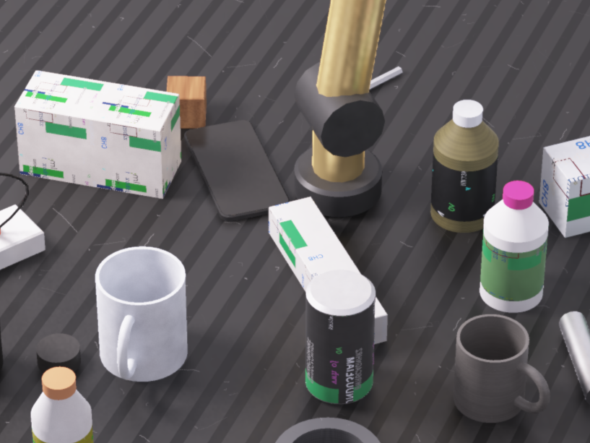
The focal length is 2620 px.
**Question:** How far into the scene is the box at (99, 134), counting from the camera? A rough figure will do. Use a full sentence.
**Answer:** The depth at the box at (99, 134) is 2.8 meters.

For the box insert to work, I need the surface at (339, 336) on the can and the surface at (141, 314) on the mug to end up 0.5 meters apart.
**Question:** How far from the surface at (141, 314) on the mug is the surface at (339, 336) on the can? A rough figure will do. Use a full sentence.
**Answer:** The direct distance between the surface at (339, 336) on the can and the surface at (141, 314) on the mug works out to 0.2 meters.

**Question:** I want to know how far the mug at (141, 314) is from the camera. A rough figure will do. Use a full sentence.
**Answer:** Seen from the camera, the mug at (141, 314) lies at a depth of 2.5 meters.

